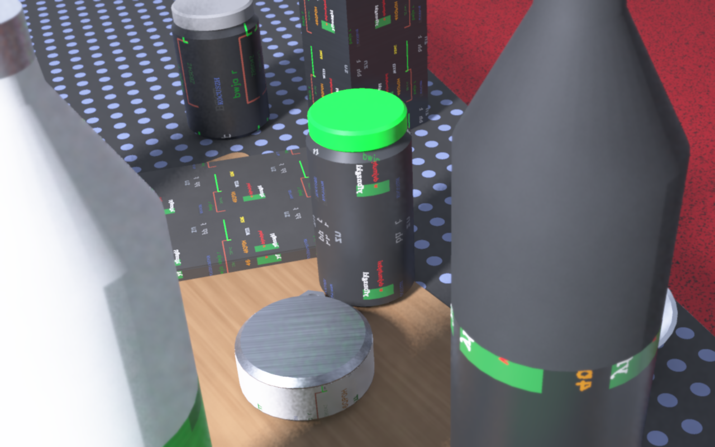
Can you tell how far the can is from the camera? 55.1 centimeters
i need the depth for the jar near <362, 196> 58.5 centimeters
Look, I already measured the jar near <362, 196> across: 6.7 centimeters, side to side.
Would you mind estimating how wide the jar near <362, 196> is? 6.7 centimeters
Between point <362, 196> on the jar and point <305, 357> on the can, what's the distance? 10.9 centimeters
